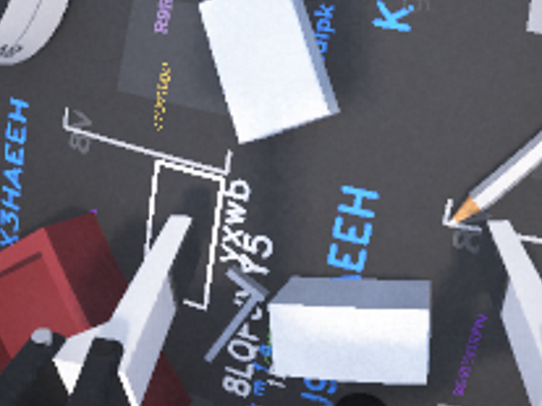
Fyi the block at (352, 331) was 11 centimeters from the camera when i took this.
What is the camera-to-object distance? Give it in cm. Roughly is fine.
11 centimeters.
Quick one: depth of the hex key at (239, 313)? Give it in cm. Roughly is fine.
Depth: 14 centimeters.
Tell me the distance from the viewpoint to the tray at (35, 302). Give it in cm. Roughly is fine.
16 centimeters from the camera.
